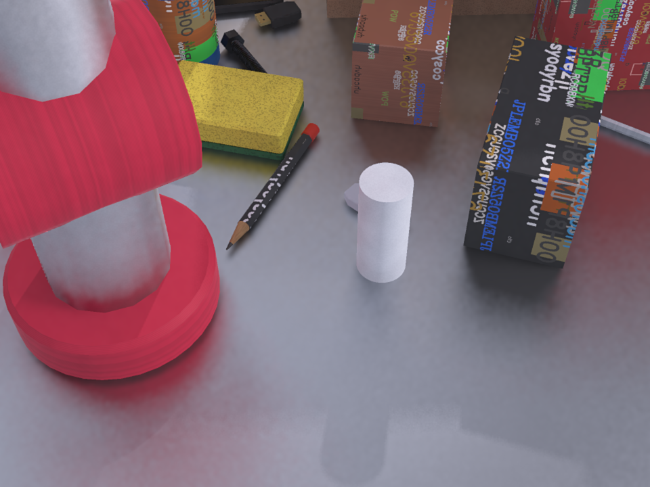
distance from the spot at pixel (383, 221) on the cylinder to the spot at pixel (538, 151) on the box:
10.6 centimeters
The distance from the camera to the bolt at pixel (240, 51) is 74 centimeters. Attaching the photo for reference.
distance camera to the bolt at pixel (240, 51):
74 centimeters
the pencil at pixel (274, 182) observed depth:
64.7 centimeters
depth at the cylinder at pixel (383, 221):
55.4 centimeters
